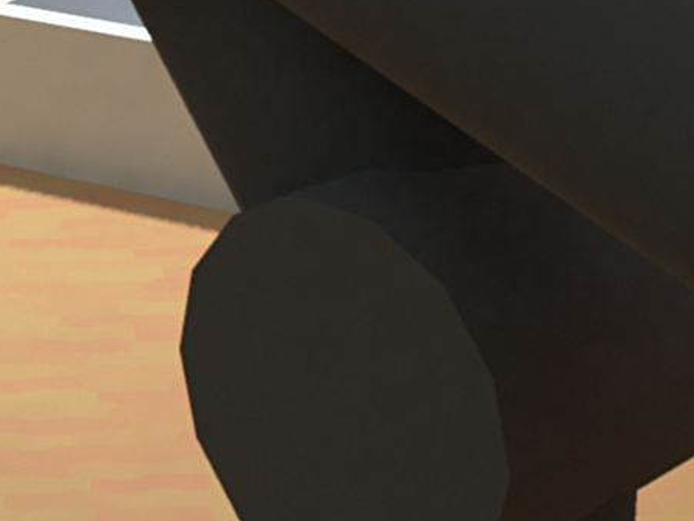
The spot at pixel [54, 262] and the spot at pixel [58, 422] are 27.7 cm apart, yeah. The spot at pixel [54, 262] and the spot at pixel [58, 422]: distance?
I get 27.7 cm.

